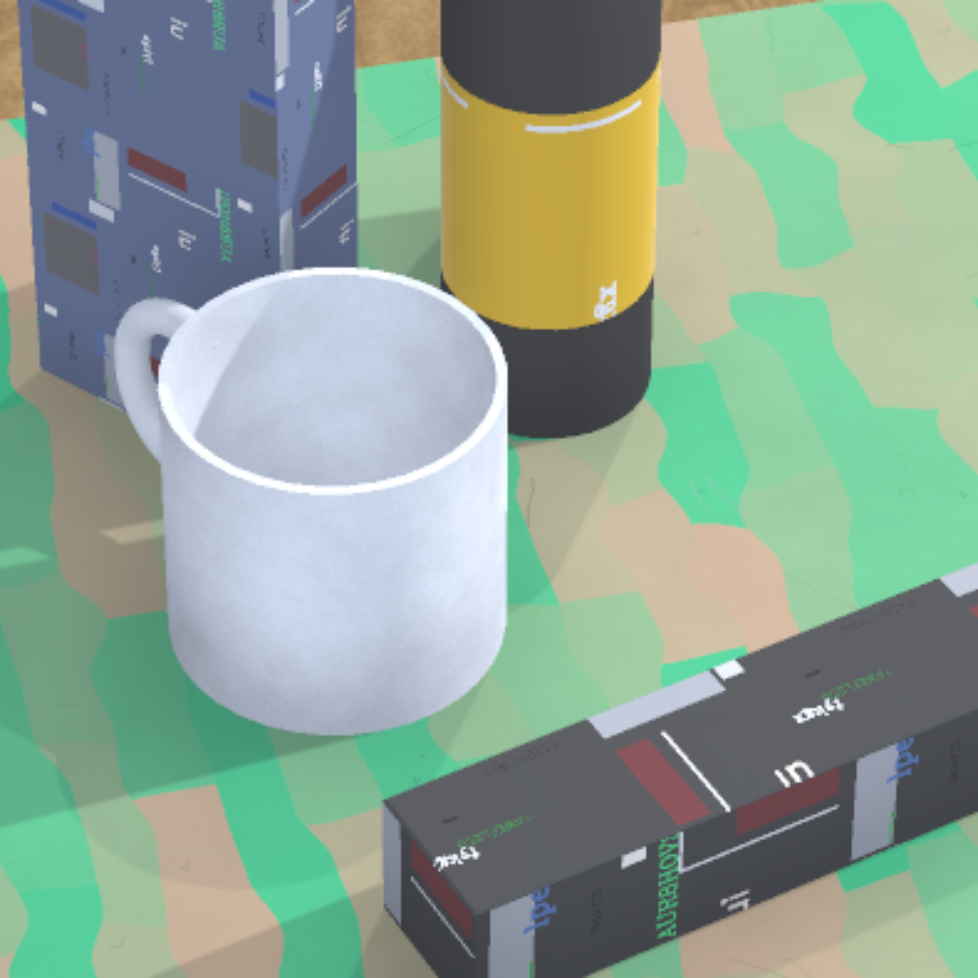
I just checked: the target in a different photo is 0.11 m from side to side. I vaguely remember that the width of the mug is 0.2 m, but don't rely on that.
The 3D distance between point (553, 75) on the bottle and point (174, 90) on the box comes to 0.1 m.
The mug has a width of 0.1 m.
